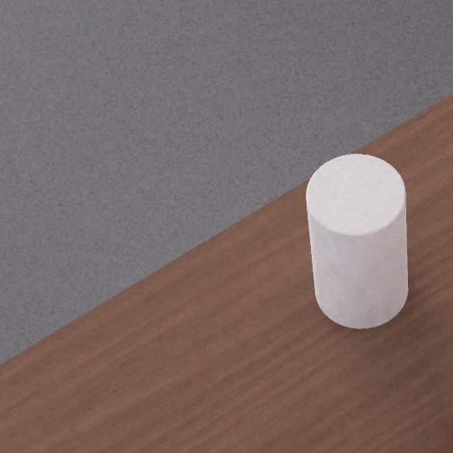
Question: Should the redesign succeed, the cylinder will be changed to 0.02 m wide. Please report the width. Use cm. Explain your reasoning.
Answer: Distance from the camera ≈ 82.1 cm
Endpoints: (311, 244), (406, 238)
Size in pixels = √((406 − 311)² + (244 − 238)²) = 95 px
Focal length ≈ 2100 px
Physical size = distance from the camera × size in pixels ÷ focal length = 82.1 × 95 ÷ 2100 = 3.7 cm
